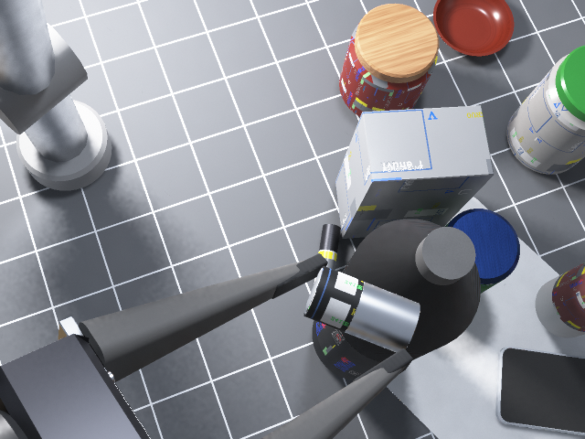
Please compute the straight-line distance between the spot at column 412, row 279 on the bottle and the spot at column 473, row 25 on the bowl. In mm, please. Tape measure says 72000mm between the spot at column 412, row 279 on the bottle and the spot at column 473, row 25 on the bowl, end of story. That 72000mm doesn't fit this picture. I'd estimate 479mm.
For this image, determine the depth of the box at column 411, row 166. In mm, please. The box at column 411, row 166 sits about 570mm away.
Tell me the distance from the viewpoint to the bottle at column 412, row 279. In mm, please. 419mm or so.
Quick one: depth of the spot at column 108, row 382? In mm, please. About 257mm.
